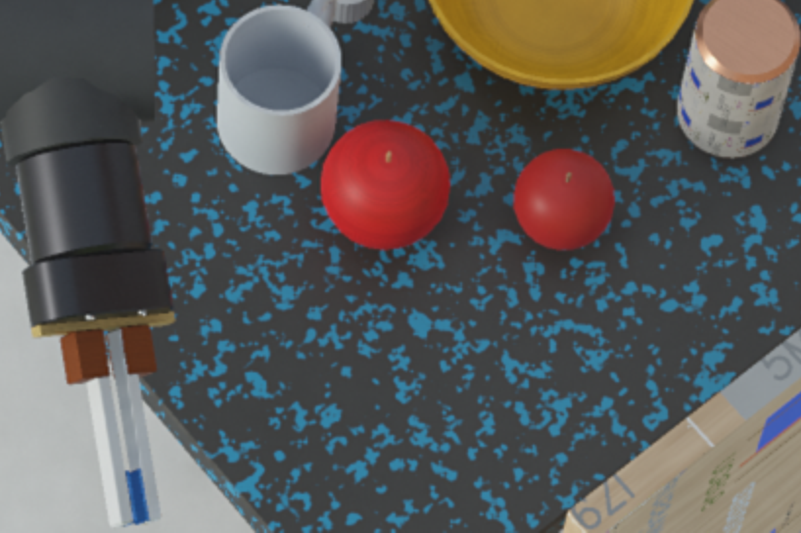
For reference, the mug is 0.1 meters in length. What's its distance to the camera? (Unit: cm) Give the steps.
True size ≈ 10.0 cm, as given
Endpoints: (279, 6), (279, 173)
Size in the image = 173 - 6 = 167 px
Focal length ≈ 4980 px
Depth = focal length * true size / size in the image = 4980 * 10.0 / 167 = 298.2 cm
